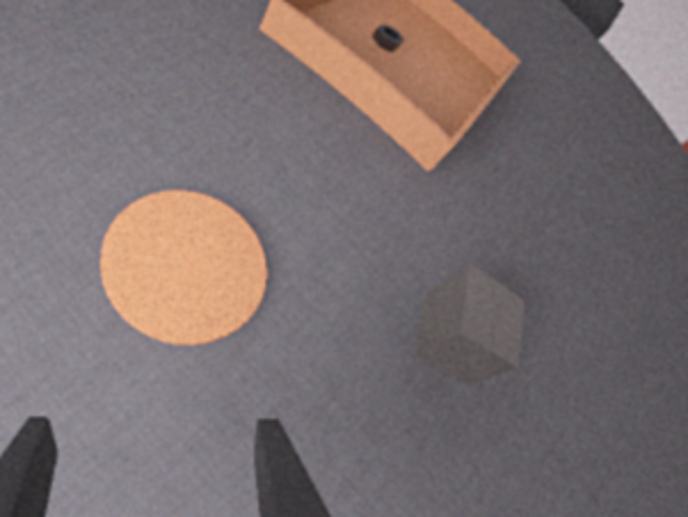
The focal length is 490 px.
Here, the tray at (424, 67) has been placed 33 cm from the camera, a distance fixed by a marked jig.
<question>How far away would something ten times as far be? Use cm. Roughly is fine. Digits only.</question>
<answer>330</answer>
